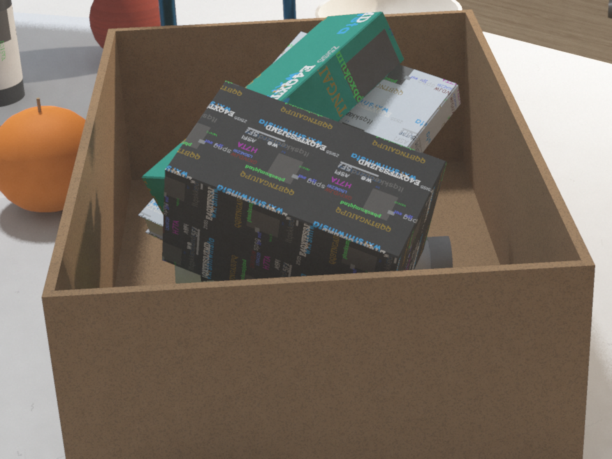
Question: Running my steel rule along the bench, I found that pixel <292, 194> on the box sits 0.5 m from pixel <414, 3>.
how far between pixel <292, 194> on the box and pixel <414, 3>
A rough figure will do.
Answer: I get 0.5 m.

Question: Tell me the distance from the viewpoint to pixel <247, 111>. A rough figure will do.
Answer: The depth is 0.54 m.

